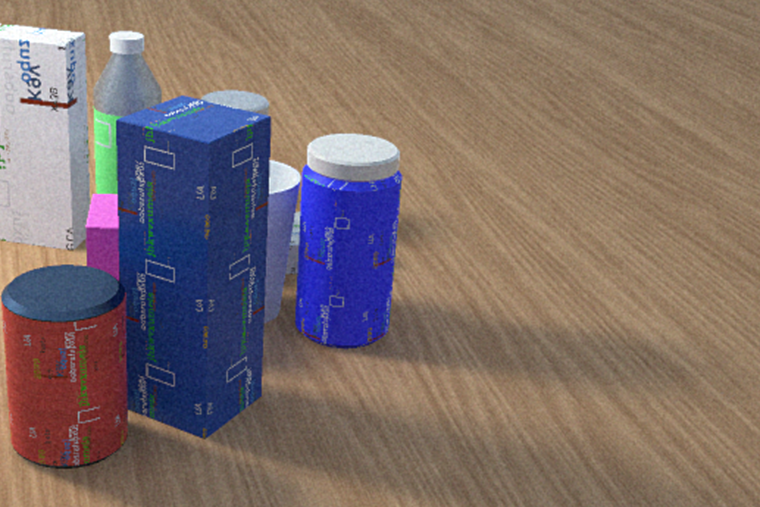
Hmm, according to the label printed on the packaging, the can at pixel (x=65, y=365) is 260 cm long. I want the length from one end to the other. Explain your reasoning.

260 cm can't be right, so I'll go by the picture.
Distance: about 74.7 cm
Edges: (63, 265), (66, 467)
Size in pixels = sqrt((66 - 63)^2 + (467 - 265)^2) = 202 px
Focal length: about 1200 px
Actual size = distance * size in pixels / focal length = 74.7 * 202 / 1200 = 12.6 cm
